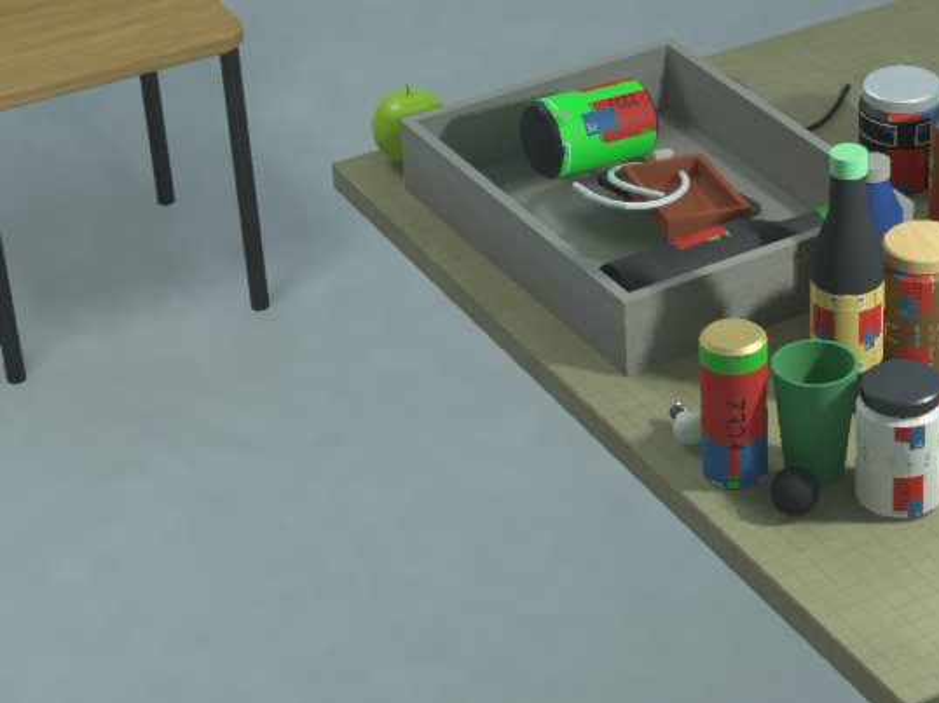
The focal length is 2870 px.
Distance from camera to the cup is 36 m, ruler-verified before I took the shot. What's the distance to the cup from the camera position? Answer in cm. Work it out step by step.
36 m can't be right, so I'll go by the picture.
Physical span ≈ 5.8 cm
Endpoints: (777, 413), (850, 413)
Span in the image = 850 − 777 = 73 px
Distance from the camera = focal length × physical span / span in the image = 2870 × 5.8 / 73 = 228.0 cm
